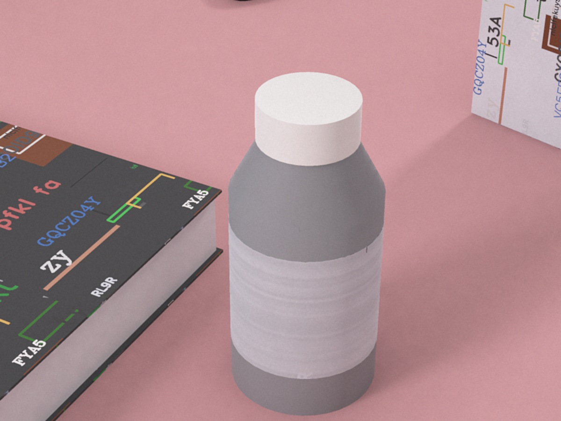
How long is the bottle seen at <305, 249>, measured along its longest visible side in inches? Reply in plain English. 4.1 inches end to end.
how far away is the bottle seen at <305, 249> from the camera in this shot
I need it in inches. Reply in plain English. Approximately 14.5 inches.
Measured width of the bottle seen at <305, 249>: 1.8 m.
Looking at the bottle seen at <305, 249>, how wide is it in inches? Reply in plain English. It looks closer to 1.8 inches, so I'd double-check that 1.8 m.
